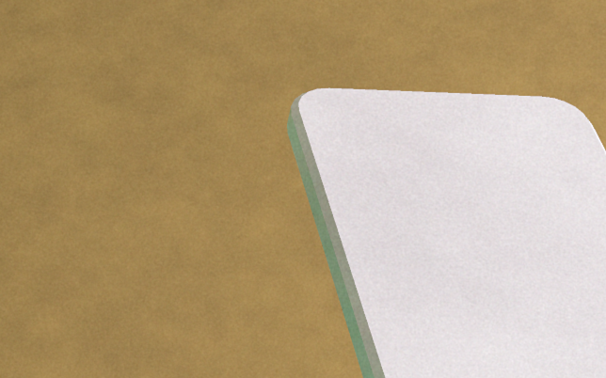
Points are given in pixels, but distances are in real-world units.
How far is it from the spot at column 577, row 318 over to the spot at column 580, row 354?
11 millimeters
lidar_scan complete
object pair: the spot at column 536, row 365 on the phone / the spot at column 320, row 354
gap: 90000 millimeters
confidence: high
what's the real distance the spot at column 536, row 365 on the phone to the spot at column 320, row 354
It looks closer to 1292 millimeters, so I'd double-check that 90000 millimeters.
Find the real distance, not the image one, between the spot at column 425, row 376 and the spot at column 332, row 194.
55 millimeters
